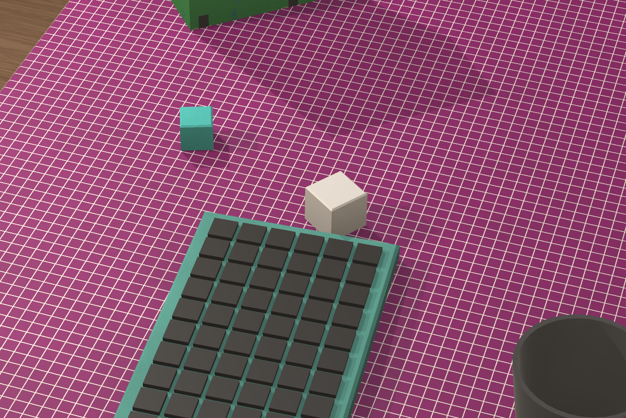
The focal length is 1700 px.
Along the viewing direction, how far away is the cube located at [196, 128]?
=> 116.2 cm
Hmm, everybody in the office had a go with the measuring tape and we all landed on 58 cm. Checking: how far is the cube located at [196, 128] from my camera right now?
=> 58 cm
